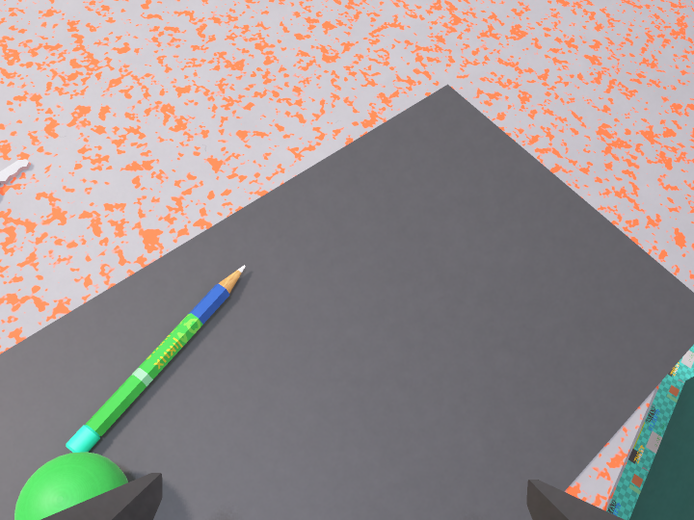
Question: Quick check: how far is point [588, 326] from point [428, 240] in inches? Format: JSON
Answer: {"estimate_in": 4}

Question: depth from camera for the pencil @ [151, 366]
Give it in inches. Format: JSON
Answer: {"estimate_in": 11.4}

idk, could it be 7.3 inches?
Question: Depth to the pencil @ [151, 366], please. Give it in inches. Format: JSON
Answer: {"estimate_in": 11.4}

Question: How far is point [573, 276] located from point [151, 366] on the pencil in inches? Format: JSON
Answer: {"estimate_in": 9.4}

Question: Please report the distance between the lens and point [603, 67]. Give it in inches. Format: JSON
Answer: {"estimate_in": 17.8}

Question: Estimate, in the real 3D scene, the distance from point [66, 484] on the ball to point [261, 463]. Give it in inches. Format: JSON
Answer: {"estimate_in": 3.3}

